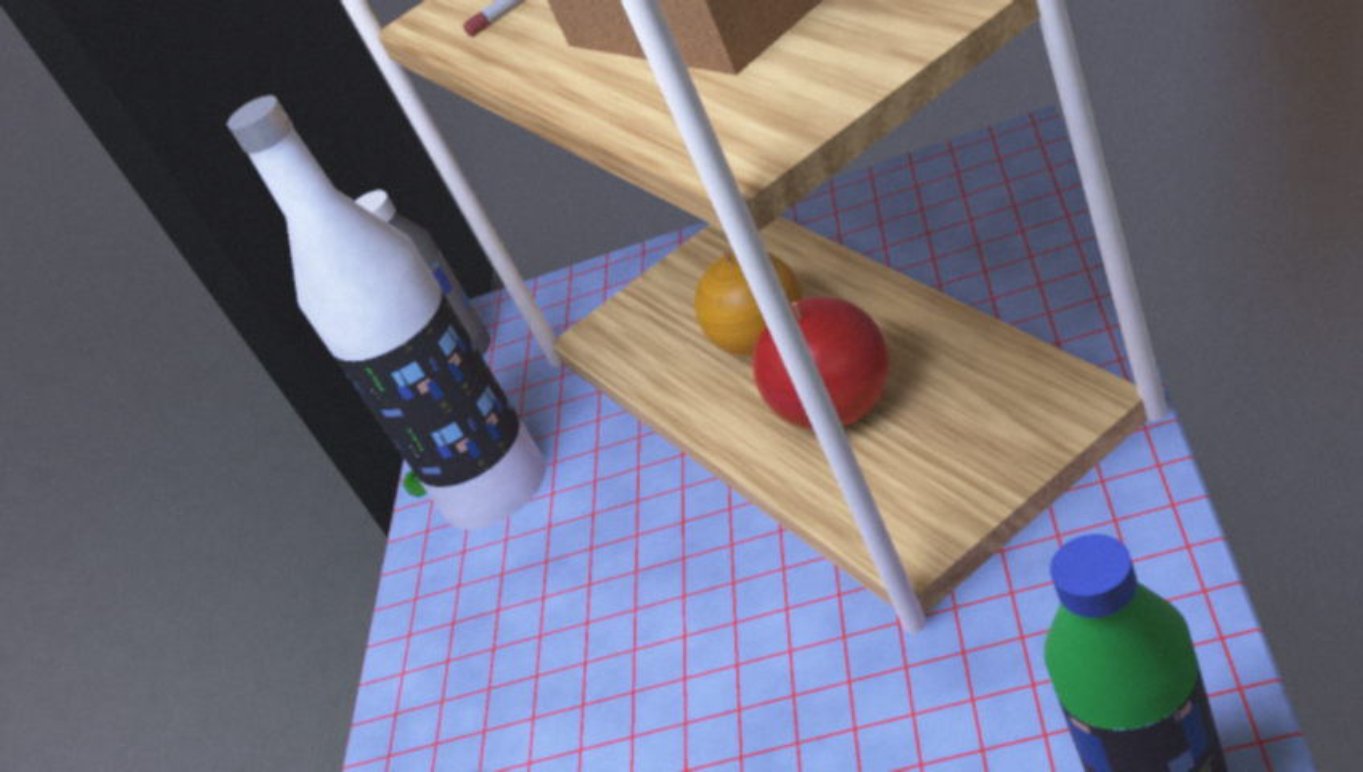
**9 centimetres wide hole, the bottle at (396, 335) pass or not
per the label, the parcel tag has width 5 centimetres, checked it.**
Yes

